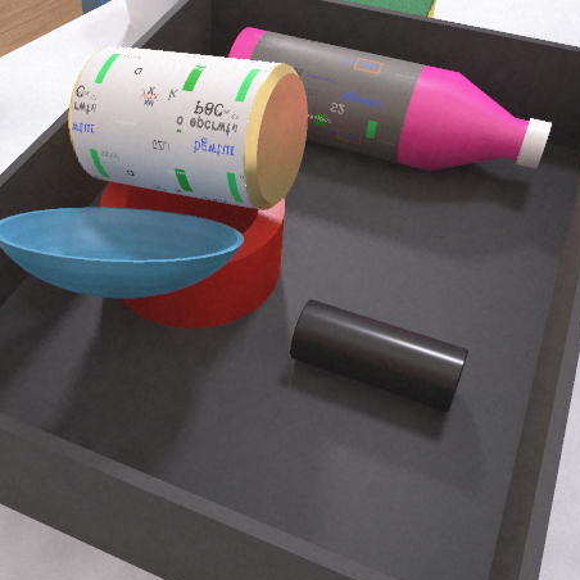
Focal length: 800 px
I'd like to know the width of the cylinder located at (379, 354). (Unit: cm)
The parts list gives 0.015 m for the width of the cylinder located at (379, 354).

1.5

